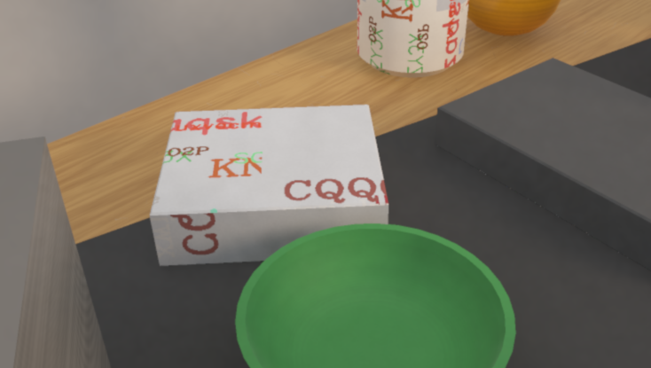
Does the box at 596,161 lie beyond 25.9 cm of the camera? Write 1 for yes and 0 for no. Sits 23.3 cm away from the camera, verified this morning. 0
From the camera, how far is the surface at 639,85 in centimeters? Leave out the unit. 31.2
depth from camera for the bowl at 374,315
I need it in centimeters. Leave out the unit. 19.8
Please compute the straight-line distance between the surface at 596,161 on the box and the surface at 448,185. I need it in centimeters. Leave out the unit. 5
